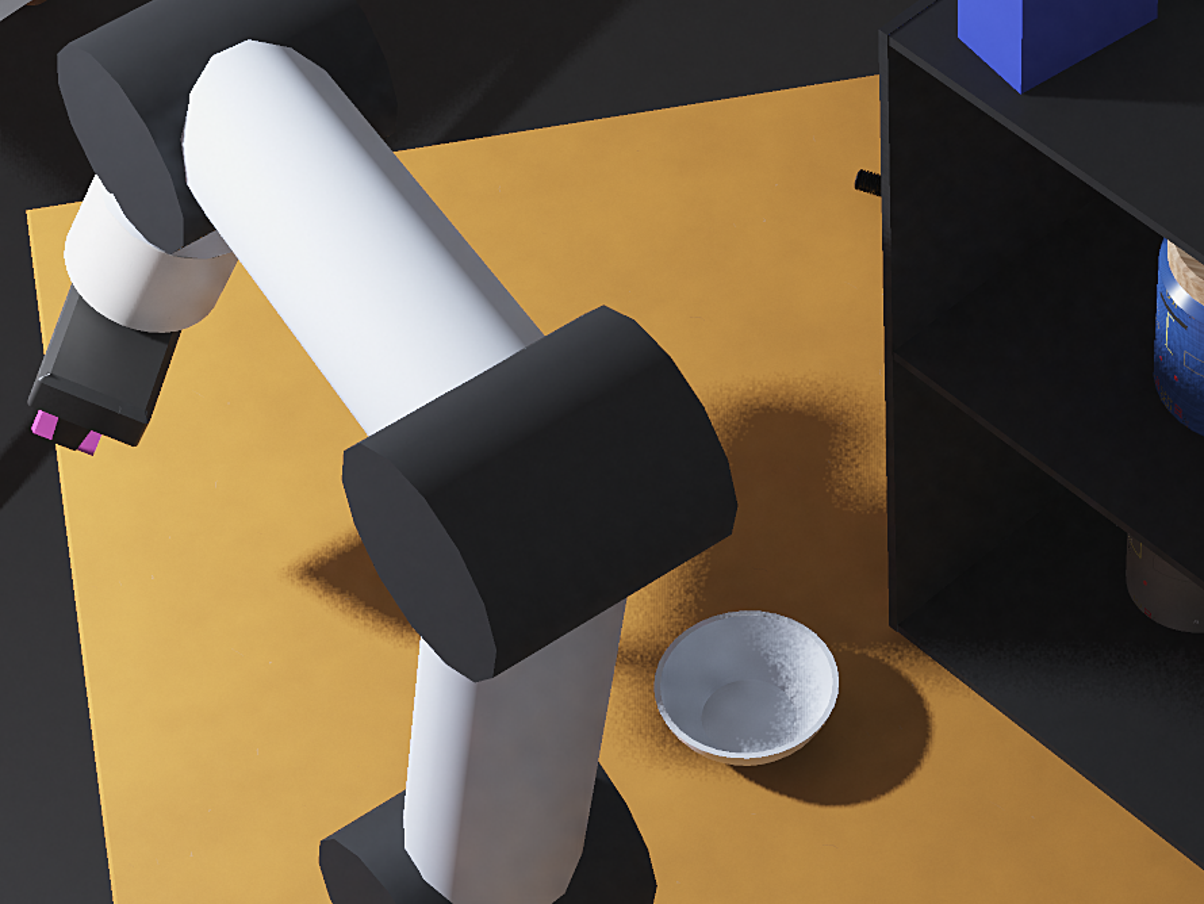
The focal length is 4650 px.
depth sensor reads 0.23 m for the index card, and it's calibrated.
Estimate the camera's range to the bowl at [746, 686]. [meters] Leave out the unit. 2.26
